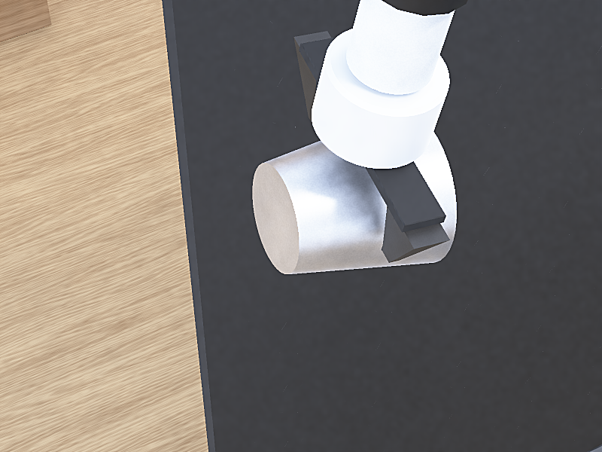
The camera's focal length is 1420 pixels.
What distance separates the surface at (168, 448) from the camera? 196.4 centimeters.
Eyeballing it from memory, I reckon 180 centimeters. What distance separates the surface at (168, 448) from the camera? 196.4 centimeters.
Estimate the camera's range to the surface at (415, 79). 66.7 centimeters.
